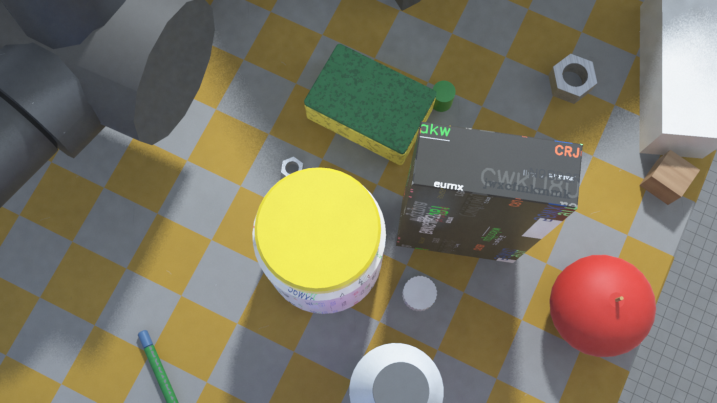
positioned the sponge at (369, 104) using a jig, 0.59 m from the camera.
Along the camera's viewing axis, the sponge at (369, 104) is 0.59 m out.
